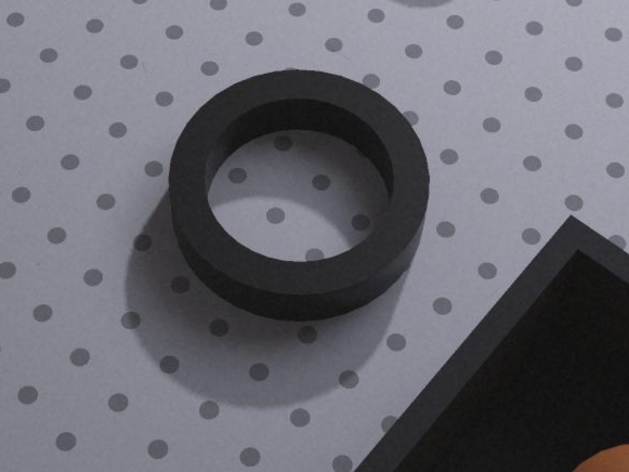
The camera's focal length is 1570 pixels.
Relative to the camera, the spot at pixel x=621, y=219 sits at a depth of 26in.
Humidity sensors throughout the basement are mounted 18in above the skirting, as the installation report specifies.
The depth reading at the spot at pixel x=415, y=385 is 24in.
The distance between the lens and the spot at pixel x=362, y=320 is 25in.
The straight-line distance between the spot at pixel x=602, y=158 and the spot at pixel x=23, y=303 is 10in.
